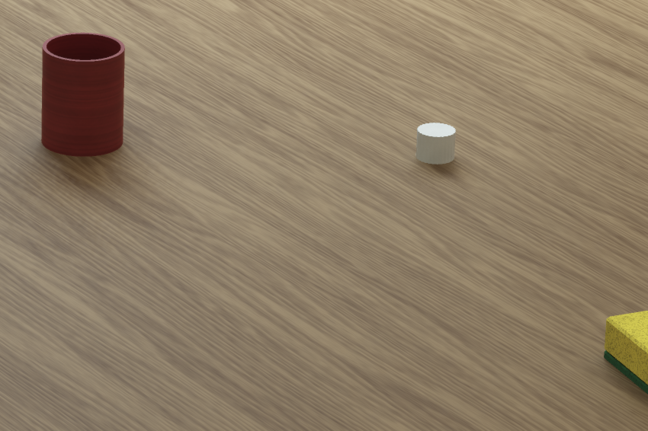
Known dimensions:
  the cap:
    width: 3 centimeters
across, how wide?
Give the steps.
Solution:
True span ≈ 3.0 cm (your figure)
There's nothing to calculate: the width is 3.0 cm.
